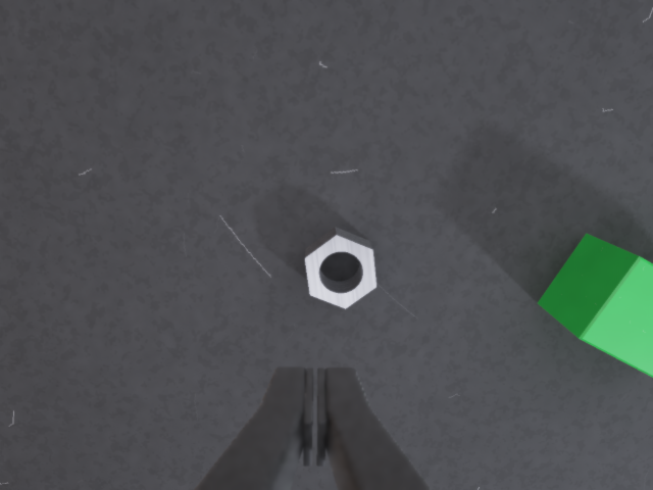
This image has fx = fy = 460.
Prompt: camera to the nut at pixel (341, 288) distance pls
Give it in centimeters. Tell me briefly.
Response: Somewhere near 22.8 cm.

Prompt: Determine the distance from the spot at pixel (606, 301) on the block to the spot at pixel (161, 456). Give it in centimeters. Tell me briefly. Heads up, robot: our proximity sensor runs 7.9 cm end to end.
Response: 24.4 cm or so.

